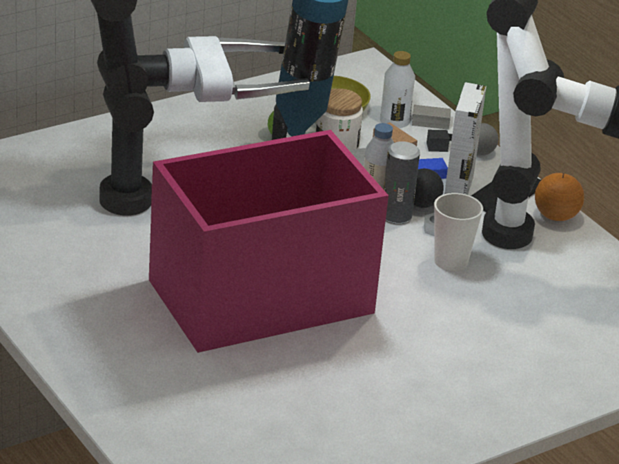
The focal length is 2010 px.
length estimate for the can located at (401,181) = 14 cm
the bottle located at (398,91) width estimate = 5 cm
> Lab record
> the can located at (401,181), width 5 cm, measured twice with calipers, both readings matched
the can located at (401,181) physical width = 5 cm
